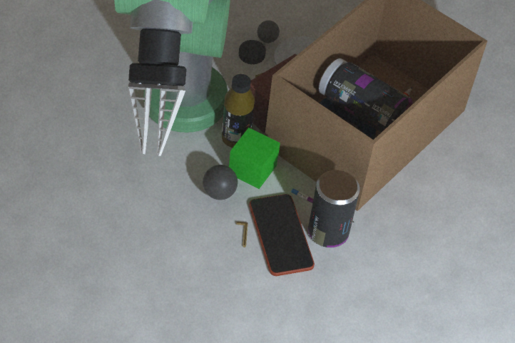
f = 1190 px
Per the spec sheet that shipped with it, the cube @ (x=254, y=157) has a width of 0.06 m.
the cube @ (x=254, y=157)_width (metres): 0.06
